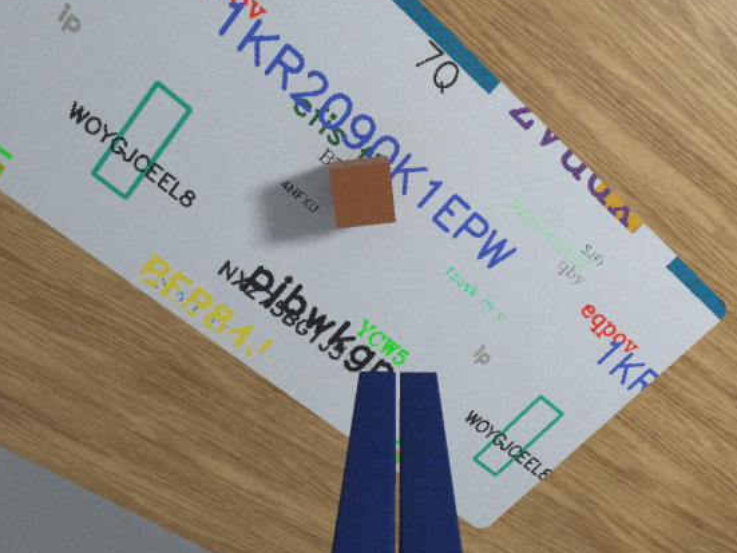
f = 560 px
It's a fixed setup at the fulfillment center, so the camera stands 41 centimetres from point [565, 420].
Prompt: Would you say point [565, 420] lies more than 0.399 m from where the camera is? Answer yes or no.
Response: yes

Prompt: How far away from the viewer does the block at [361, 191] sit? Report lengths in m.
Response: approximately 0.32 m

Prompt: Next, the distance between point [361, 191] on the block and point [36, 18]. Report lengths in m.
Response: approximately 0.207 m

